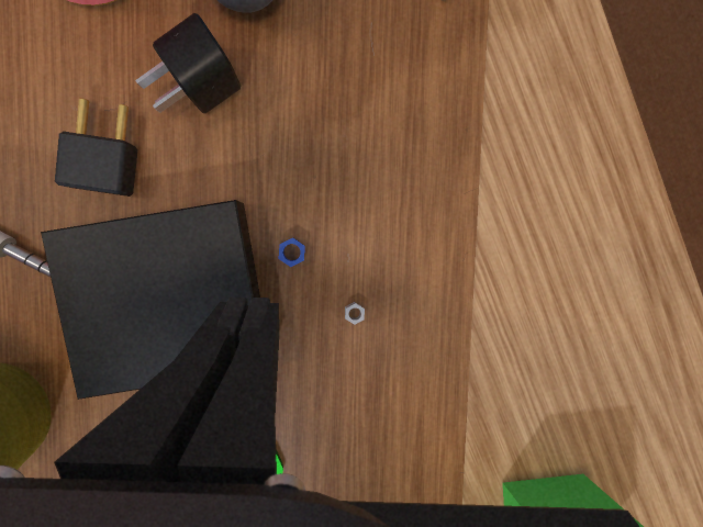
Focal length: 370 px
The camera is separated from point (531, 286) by 21 cm.
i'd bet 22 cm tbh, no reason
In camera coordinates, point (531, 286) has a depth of 21 cm.
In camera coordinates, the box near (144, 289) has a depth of 16 cm.
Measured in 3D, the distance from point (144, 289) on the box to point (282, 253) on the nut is 7 cm.
